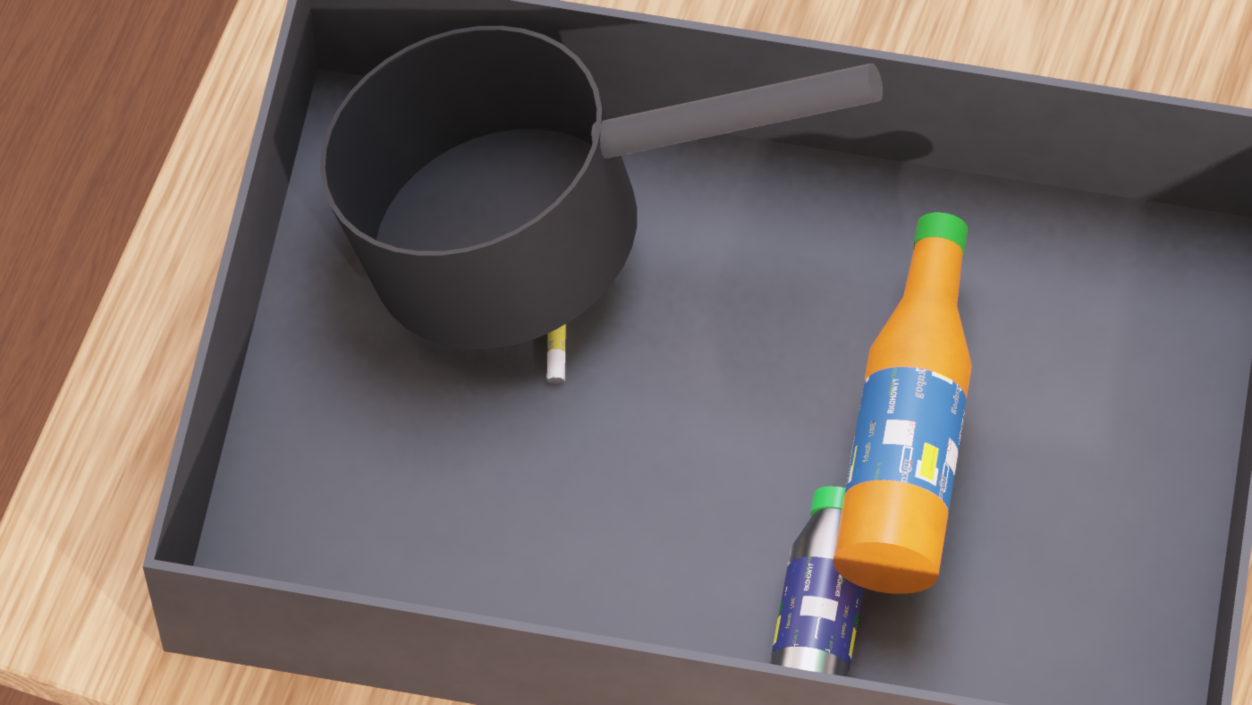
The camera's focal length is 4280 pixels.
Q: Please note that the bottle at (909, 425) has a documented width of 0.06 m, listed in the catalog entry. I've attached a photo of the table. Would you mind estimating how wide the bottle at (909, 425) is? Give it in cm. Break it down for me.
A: Actual size = 6.0 cm (from the question)
No estimate is needed, so the answer is 6.0 cm.
